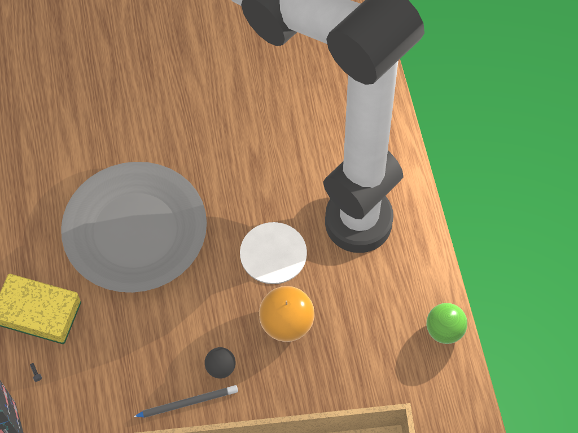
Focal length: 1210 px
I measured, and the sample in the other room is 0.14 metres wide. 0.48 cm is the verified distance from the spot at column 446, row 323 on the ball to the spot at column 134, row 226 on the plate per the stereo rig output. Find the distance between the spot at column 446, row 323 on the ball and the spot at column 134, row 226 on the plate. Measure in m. Roughly 0.48 metres. The 0.48 cm figure must have the wrong number or unit.
